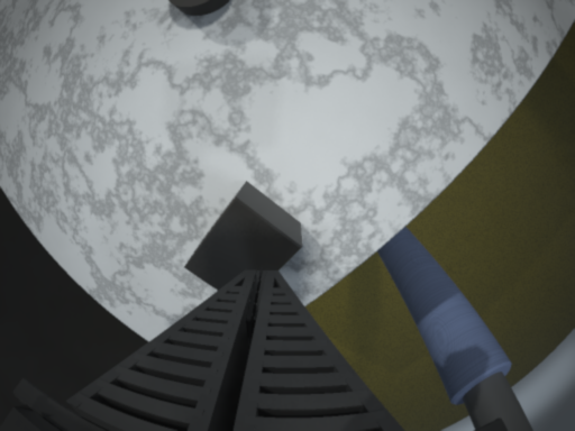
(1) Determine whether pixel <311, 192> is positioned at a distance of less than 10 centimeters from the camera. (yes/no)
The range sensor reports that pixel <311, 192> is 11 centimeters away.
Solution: no
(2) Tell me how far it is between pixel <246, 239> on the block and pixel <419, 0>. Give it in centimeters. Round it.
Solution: 14
